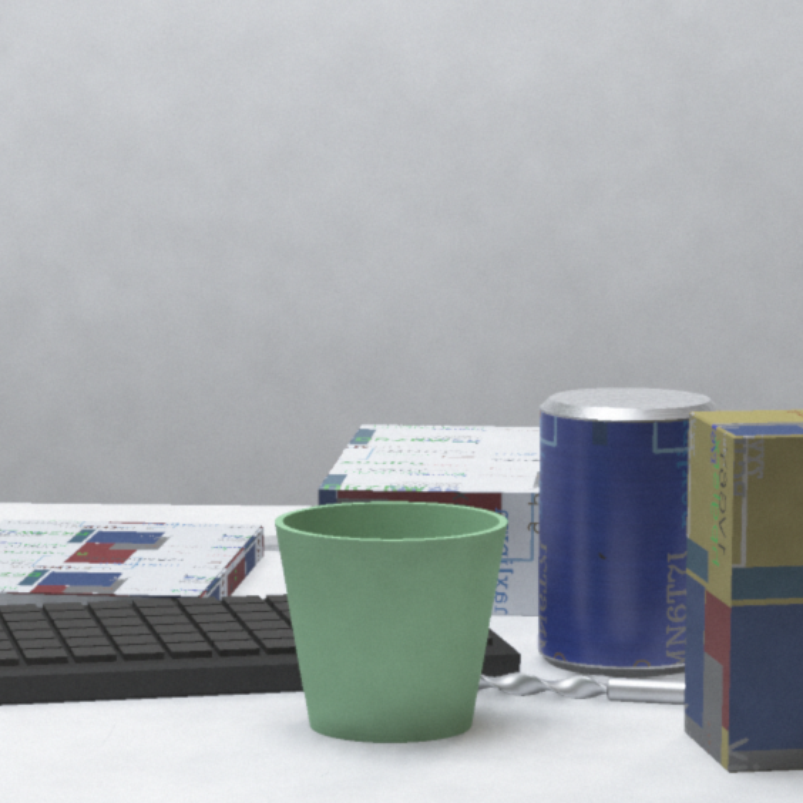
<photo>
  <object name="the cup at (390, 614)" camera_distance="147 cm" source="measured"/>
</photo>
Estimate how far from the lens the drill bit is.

~157 cm

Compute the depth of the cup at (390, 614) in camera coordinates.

147 cm

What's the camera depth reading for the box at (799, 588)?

~144 cm

